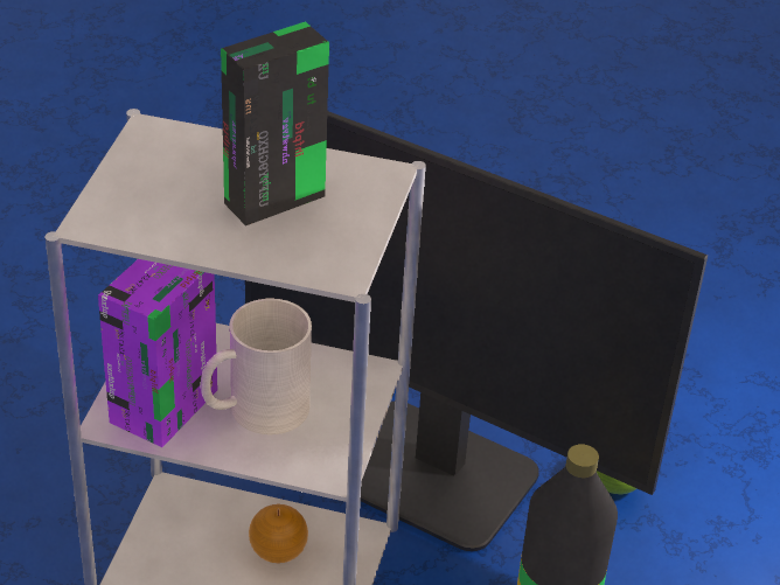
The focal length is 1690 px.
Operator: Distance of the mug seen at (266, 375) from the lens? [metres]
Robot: 1.66 m
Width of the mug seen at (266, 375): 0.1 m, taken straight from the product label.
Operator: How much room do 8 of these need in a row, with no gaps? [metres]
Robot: 0.8 m
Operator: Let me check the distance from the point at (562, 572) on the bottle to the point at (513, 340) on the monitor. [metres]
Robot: 0.26 m
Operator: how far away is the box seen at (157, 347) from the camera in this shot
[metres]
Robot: 1.55 m
